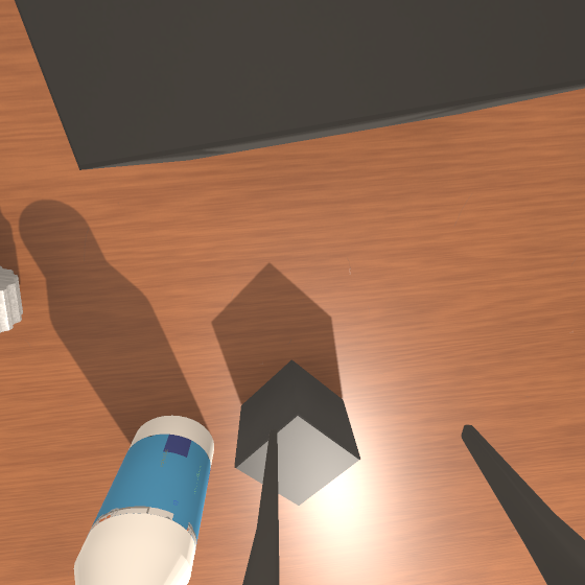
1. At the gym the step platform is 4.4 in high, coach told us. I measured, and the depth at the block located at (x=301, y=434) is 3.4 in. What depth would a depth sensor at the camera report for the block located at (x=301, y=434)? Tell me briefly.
3.4 in, going by the figure you gave.
